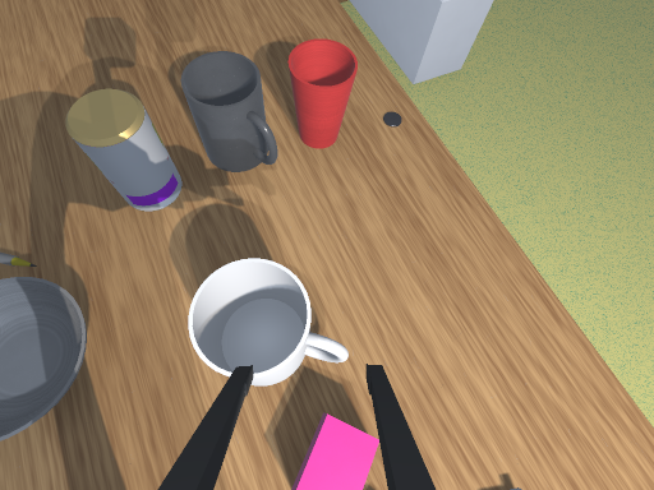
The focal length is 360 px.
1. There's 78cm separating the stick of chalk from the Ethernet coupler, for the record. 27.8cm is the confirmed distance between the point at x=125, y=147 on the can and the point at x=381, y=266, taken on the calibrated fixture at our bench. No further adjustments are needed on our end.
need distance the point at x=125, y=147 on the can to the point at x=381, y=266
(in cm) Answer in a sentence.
The 3D distance between the point at x=125, y=147 on the can and the point at x=381, y=266 comes to 27.8cm.
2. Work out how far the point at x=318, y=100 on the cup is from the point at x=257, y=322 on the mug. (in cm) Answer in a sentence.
The direct distance between the point at x=318, y=100 on the cup and the point at x=257, y=322 on the mug works out to 24.1cm.
